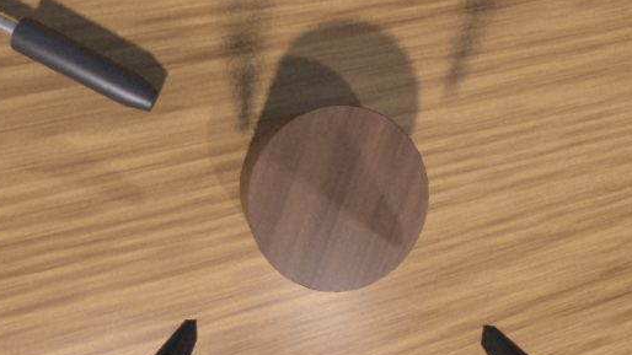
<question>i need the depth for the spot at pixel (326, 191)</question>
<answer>11.9 cm</answer>
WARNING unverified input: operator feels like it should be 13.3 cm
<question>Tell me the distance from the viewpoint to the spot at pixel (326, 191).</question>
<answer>11.9 cm</answer>
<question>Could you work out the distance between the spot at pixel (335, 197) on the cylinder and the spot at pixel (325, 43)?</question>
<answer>5.9 cm</answer>
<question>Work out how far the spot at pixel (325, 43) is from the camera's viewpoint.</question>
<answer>14.7 cm</answer>
